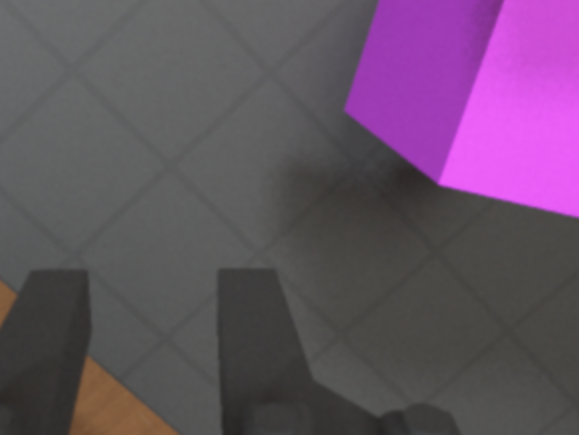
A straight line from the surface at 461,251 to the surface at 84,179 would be 5 inches long.
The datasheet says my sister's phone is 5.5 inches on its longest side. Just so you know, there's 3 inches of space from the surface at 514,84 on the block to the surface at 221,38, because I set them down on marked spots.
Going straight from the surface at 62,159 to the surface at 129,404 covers 30 inches.
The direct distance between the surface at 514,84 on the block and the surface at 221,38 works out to 3 inches.
